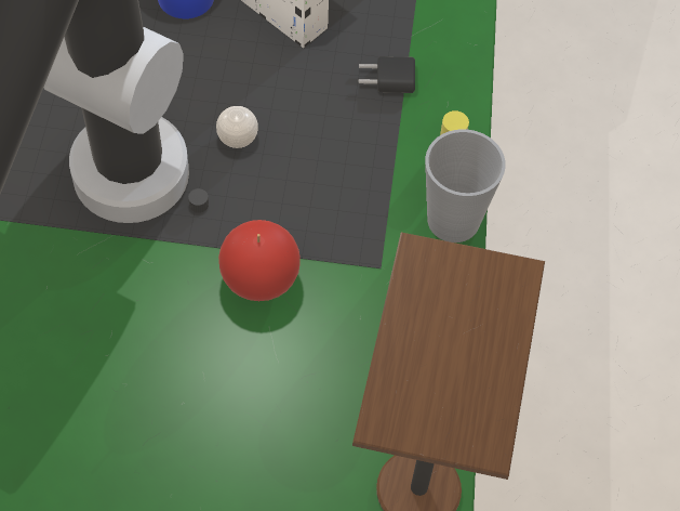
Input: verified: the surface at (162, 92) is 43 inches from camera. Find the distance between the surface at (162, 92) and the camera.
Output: 43 inches
